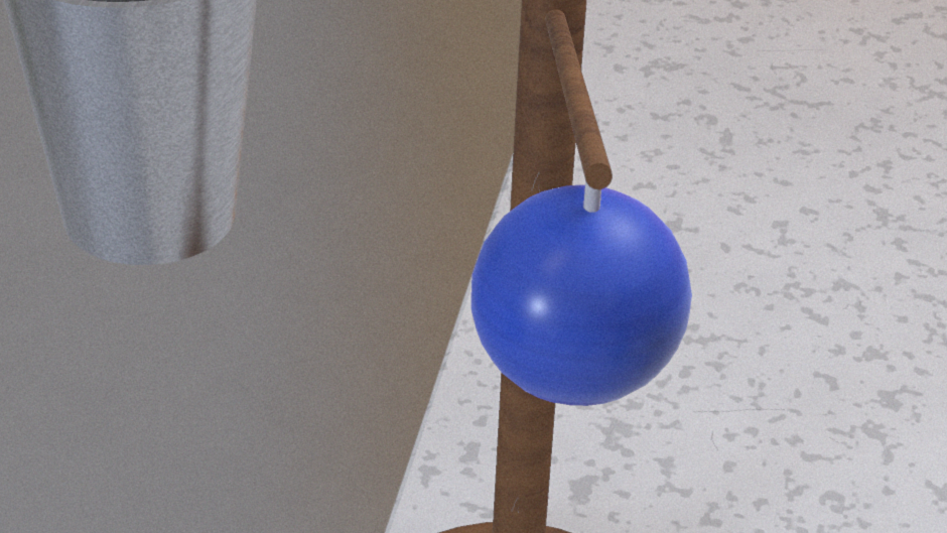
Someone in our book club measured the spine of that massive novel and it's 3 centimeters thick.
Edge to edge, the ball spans 4.2 centimeters.
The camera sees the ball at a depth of 37.3 centimeters.
